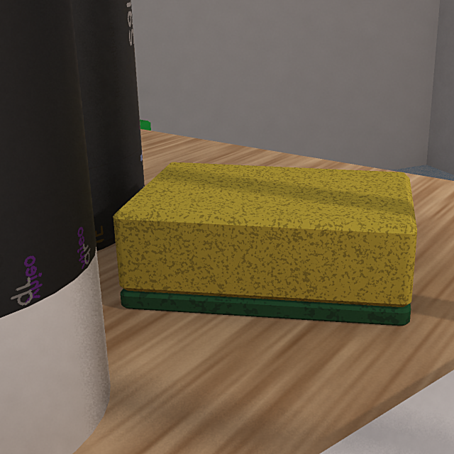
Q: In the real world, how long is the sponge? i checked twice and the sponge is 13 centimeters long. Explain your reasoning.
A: Actual size ≈ 13.0 cm (given)
Answer: 13.0 cm
